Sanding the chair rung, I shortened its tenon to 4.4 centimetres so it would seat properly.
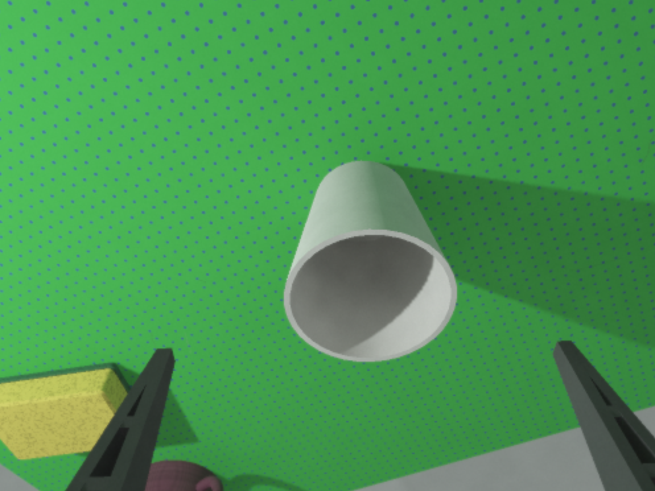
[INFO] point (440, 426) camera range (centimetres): 48.5
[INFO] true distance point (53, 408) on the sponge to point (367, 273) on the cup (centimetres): 27.1
